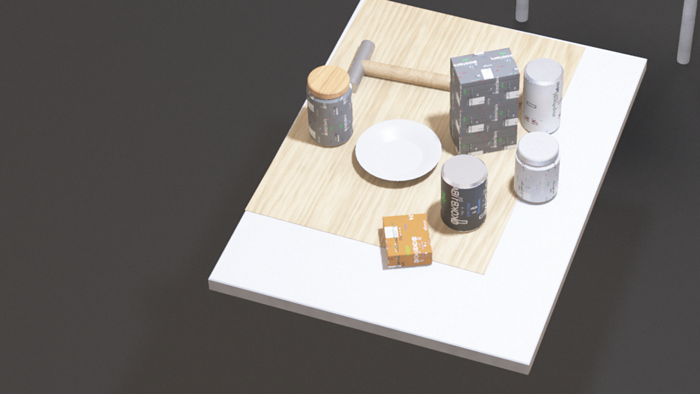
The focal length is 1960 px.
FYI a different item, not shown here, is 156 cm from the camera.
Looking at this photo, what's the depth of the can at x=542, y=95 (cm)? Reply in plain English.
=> Measured from the camera, the can at x=542, y=95 is 322 cm away.
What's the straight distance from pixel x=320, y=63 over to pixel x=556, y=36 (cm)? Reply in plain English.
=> Pixel x=320, y=63 and pixel x=556, y=36 are 54 cm apart.
